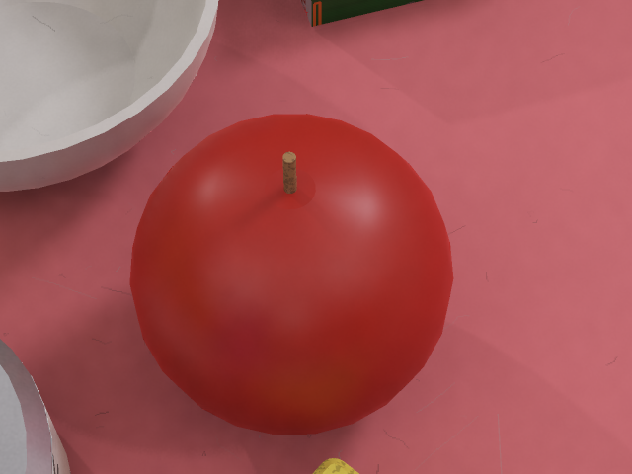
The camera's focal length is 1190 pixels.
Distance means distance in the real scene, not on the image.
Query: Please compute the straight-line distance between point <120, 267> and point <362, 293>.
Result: 3.5 inches
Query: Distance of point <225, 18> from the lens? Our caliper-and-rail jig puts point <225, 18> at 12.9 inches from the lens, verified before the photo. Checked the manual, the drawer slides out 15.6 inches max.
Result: 12.9 inches
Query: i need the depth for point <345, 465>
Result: 9.1 inches
